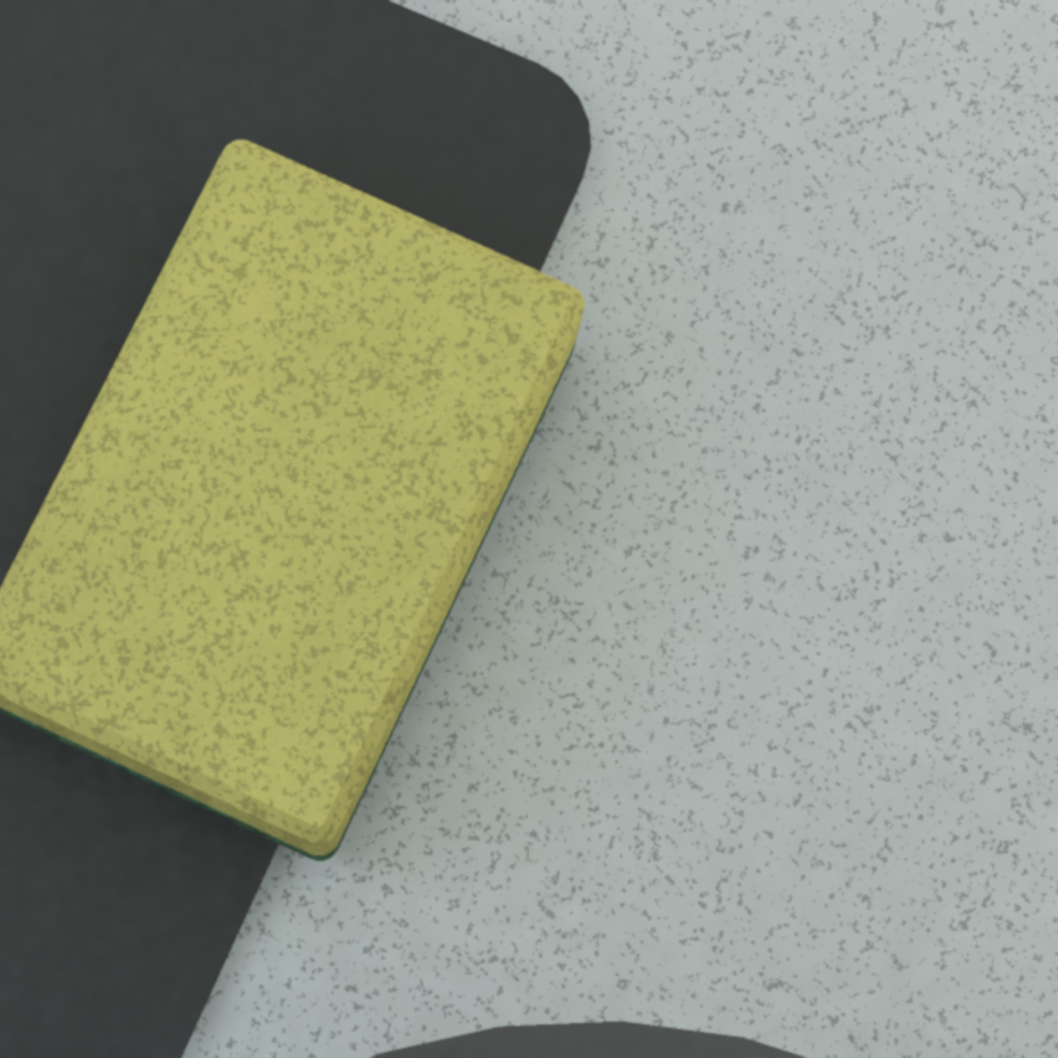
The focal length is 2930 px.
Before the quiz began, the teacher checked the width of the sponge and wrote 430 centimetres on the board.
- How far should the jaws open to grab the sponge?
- About 5.7 centimetres, going by the photo. Is 430 centimetres a typo?
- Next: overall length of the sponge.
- 8.7 centimetres
